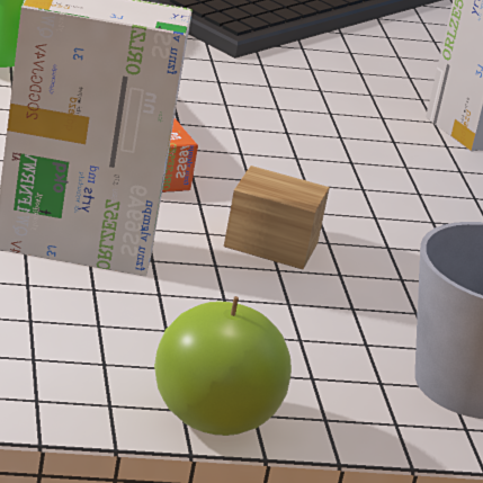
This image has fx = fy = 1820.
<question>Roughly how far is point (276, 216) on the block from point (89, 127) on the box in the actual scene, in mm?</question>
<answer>I get 137mm.</answer>
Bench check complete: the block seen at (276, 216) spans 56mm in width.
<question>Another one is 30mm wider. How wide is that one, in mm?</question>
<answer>That would be 86mm.</answer>
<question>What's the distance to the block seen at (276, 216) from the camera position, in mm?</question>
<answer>The camera is 1099mm from the block seen at (276, 216).</answer>
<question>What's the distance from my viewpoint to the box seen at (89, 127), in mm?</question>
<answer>The depth is 1040mm.</answer>
